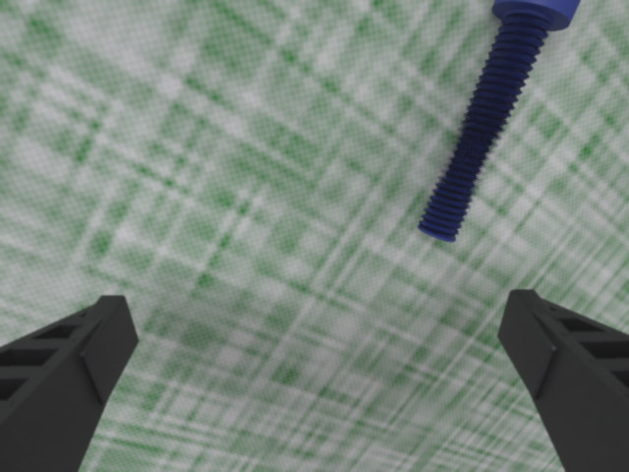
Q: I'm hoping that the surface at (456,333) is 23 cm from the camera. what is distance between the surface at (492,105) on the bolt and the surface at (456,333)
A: 11 cm.
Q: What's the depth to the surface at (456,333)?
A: 19 cm.
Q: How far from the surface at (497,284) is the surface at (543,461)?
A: 15 cm.
